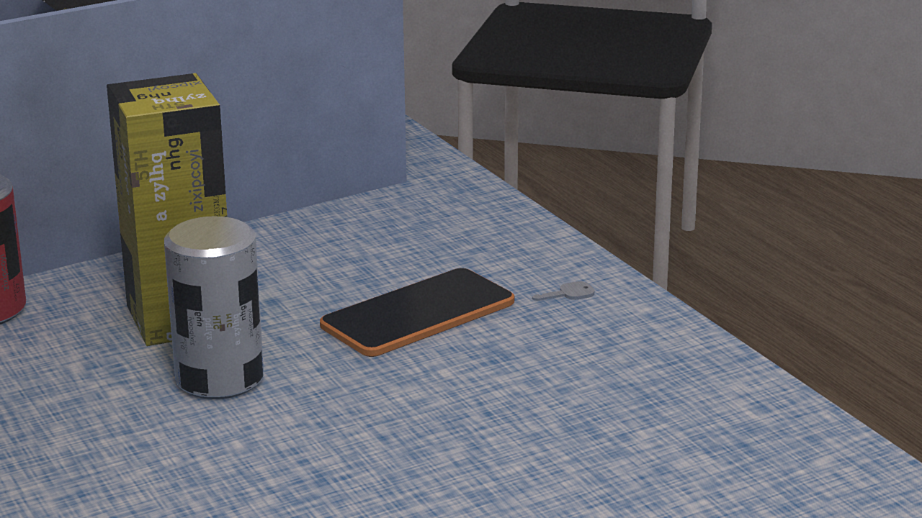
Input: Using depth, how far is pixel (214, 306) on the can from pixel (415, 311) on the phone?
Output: 0.2m
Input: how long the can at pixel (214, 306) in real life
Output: Around 0.13m long.
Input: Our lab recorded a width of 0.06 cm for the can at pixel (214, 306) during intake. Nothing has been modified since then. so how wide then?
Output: About 0.06m, going by the photo. Is 0.06 cm a typo?
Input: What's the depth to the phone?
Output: Its depth is about 1.5m.
